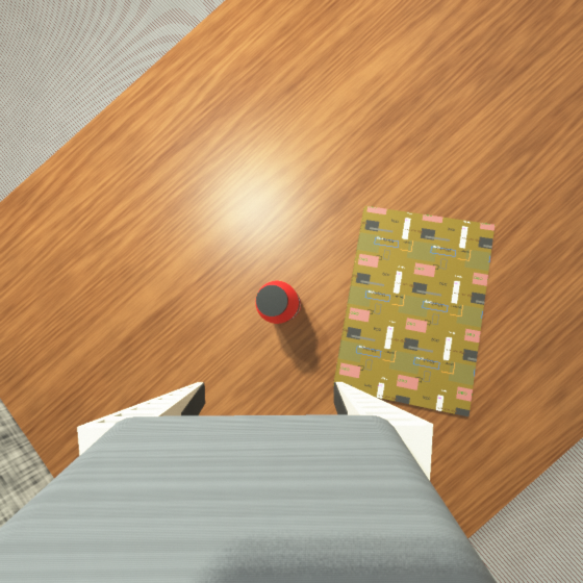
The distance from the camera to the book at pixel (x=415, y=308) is 331 mm.
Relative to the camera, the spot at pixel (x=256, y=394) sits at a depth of 348 mm.
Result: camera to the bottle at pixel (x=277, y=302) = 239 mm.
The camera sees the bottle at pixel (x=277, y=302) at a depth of 239 mm.
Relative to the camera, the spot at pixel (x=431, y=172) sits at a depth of 354 mm.
